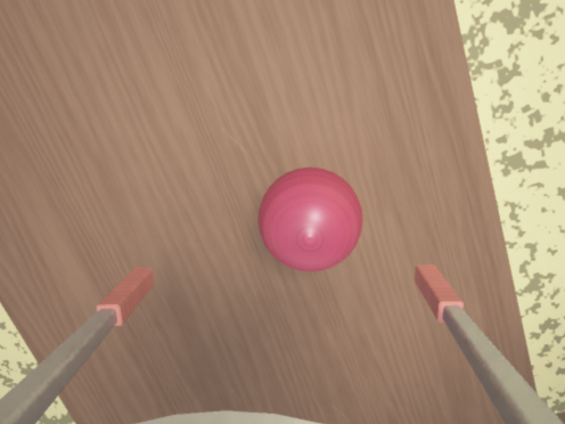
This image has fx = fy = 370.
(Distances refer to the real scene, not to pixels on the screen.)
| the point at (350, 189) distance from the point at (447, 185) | 71 millimetres |
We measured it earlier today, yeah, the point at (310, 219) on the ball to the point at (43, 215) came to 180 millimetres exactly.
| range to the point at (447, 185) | 220 millimetres |
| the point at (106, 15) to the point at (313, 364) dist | 254 millimetres |
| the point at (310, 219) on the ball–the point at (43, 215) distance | 180 millimetres |
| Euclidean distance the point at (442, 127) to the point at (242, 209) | 129 millimetres |
